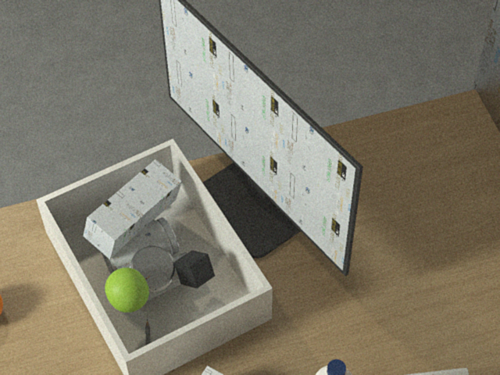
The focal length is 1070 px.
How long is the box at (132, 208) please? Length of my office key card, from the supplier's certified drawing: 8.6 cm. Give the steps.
Depth ≈ 207.4 cm
Opposite edges: (92, 243), (171, 172)
Span in pixels = √((171 - 92)² + (243 - 172)²) = 106 px
Real span = depth × span in pixels / focal length = 207.4 × 106 / 1070 = 20.5 cm
